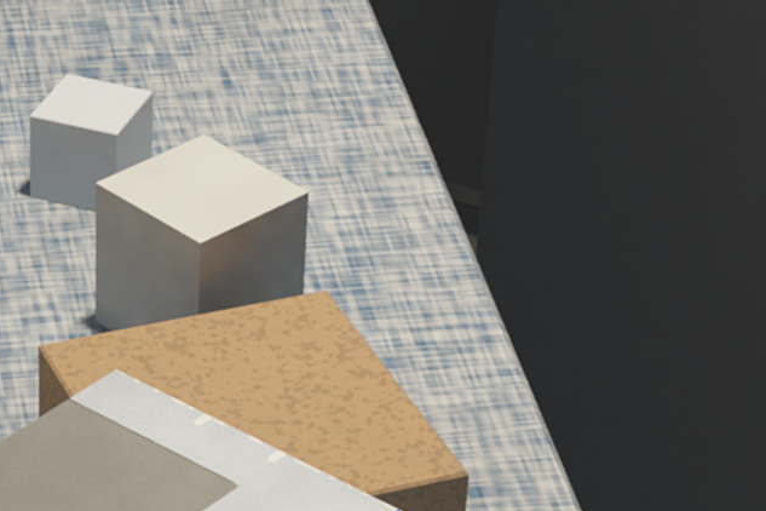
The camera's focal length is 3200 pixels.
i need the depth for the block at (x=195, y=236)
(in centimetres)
82.8 cm.
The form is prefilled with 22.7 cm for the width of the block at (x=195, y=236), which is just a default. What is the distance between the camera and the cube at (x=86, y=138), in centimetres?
90.9 cm.
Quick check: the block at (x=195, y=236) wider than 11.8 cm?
No.
